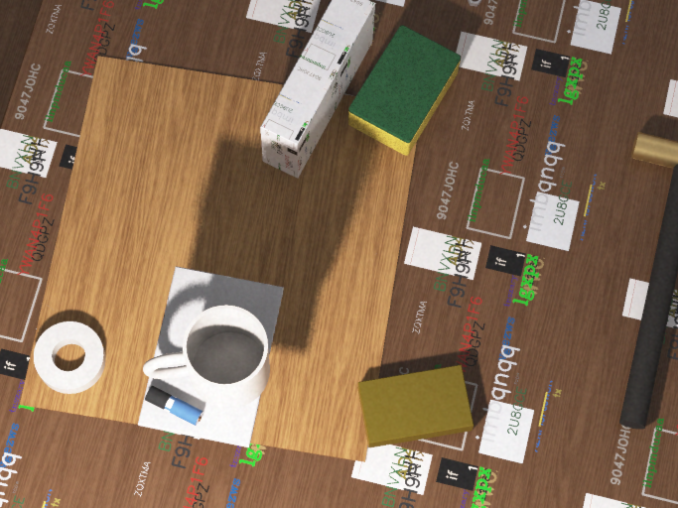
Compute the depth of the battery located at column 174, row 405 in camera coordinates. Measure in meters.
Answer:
roughly 1.47 m
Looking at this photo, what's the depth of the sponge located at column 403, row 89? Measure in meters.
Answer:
roughly 1.7 m
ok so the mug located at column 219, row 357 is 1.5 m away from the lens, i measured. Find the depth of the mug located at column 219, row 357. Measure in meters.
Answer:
1.5 m
